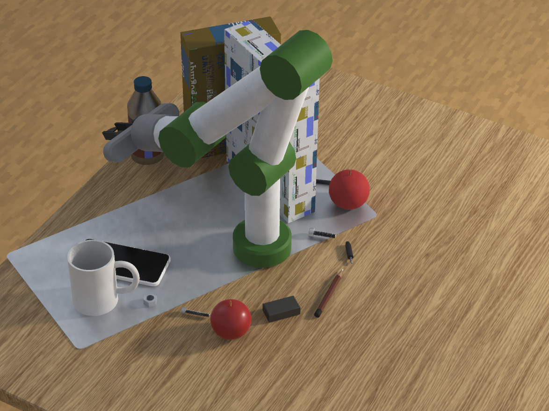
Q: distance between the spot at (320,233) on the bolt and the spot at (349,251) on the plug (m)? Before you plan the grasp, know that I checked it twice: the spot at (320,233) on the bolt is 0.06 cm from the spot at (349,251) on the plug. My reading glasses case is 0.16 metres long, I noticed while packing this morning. That 0.06 cm doesn't fit this picture. I'd estimate 0.06 metres.
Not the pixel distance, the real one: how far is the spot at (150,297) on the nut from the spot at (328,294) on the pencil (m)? The distance is about 0.28 metres.
